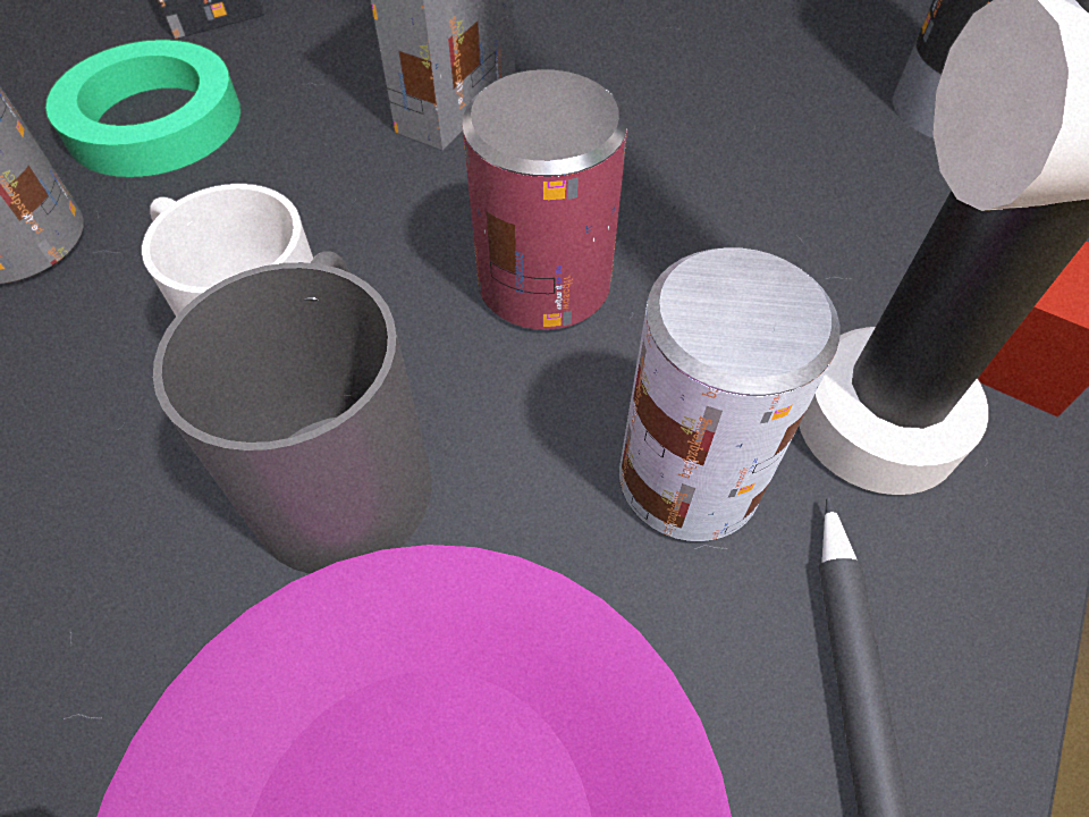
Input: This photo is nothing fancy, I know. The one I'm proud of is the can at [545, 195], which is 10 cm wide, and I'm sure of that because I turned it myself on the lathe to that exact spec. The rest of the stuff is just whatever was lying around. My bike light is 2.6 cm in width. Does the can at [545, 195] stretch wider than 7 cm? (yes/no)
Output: yes
